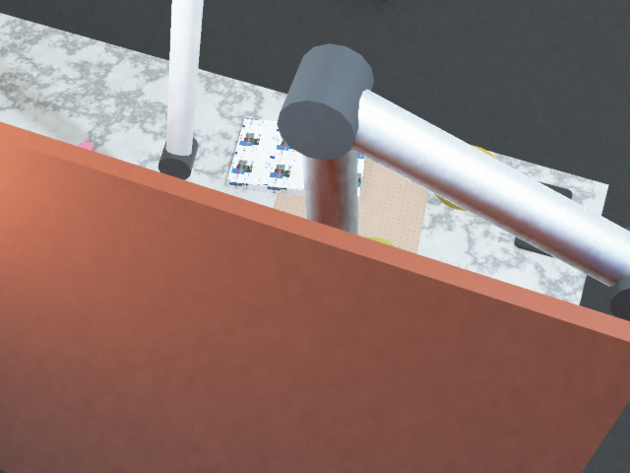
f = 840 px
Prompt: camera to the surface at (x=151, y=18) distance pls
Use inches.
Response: 112.5

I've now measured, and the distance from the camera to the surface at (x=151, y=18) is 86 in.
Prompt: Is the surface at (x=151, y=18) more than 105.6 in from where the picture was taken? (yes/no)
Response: no

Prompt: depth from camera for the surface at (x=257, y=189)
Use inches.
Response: 44.5

